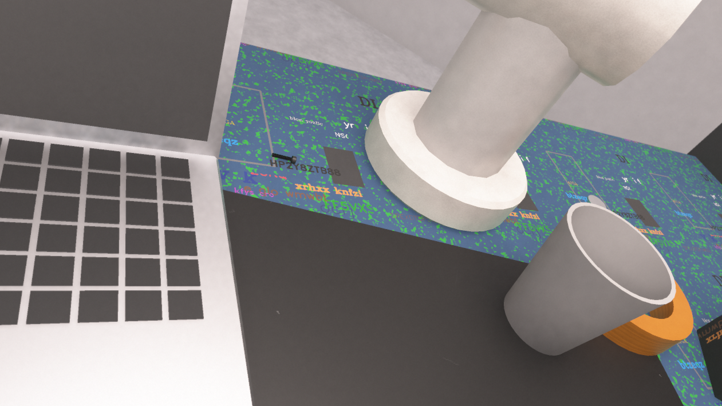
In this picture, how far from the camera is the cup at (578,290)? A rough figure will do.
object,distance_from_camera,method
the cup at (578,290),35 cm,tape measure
It's 35 cm, as stated.
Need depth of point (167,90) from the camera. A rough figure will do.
34 cm from the camera.
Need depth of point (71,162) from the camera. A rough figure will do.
It's 32 cm away.
